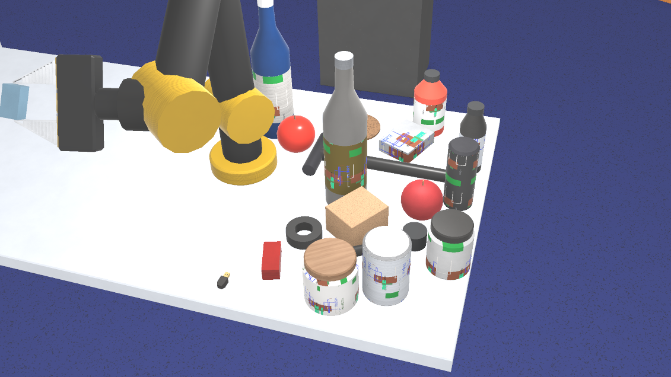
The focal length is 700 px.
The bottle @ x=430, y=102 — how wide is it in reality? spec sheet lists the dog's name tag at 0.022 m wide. about 0.063 m
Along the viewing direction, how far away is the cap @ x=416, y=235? about 1.176 m
